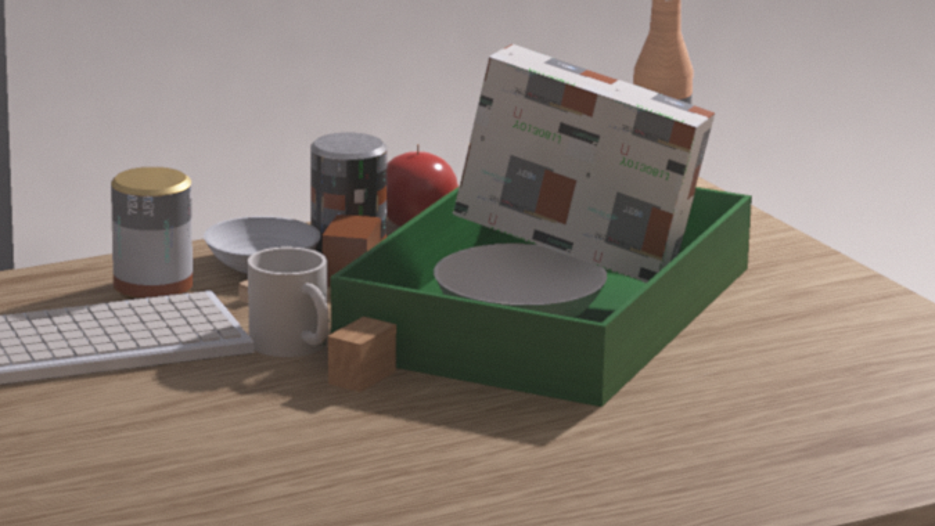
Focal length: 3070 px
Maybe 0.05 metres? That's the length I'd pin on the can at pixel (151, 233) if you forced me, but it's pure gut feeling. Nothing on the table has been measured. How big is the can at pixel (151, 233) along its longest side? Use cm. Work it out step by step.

Depth: about 284.3 cm
Endpoints: (150, 166), (153, 296)
Size in the image = sqrt((153 - 150)^2 + (296 - 166)^2) = 130 px
Physical size = depth * size in the image / focal length = 284.3 * 130 / 3070 = 12.0 cm
